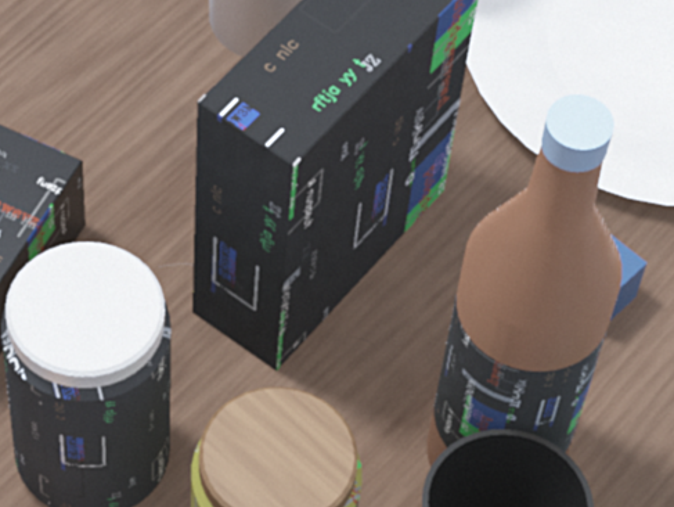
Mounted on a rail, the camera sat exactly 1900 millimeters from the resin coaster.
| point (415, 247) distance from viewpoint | 1360 millimeters |
